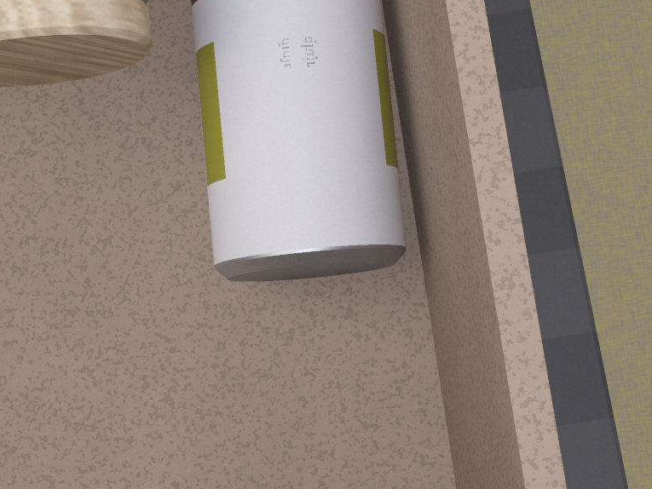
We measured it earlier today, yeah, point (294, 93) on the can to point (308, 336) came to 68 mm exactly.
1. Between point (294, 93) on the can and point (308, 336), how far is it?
It comes to 68 mm.
